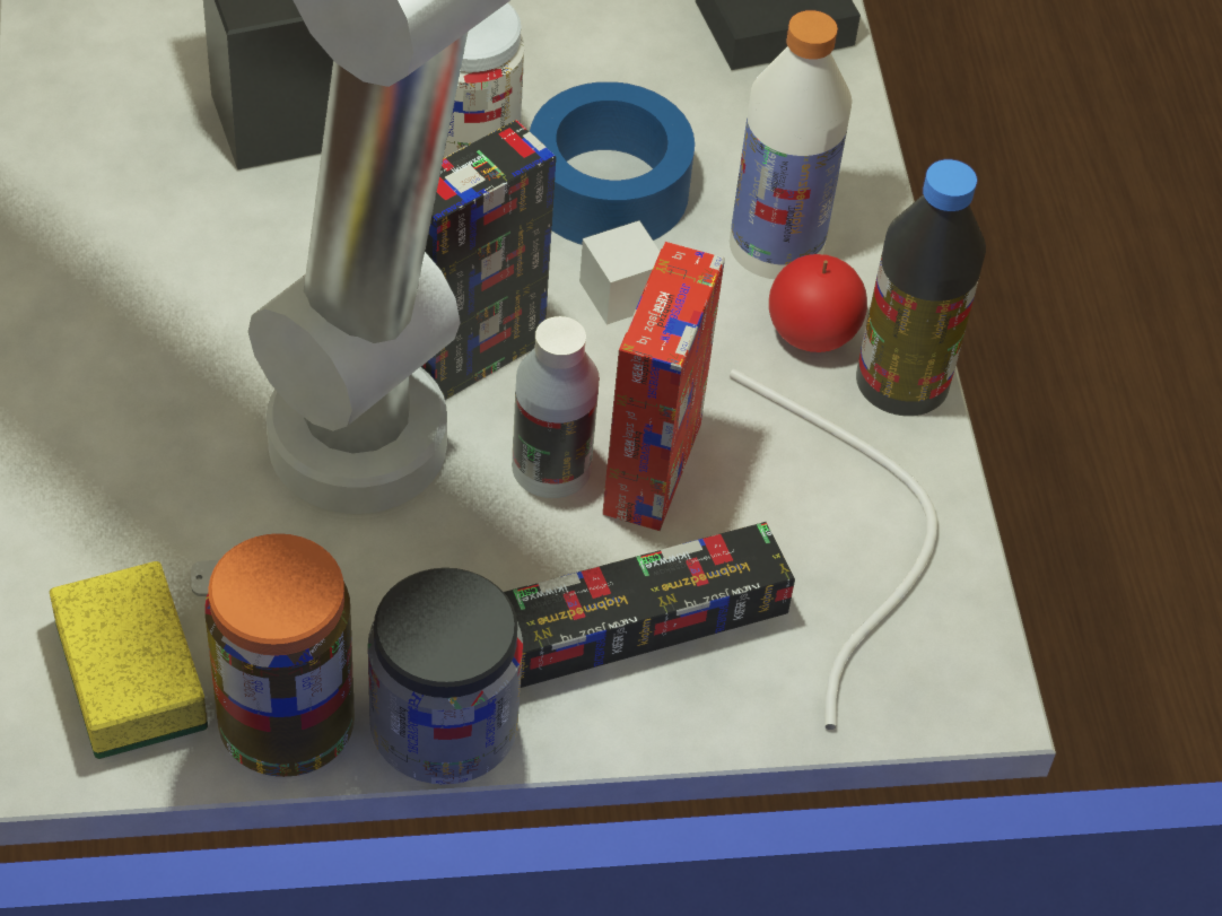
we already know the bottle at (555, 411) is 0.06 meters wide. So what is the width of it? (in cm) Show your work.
Actual size ≈ 6.0 cm, as given
So the width is 6.0 cm.
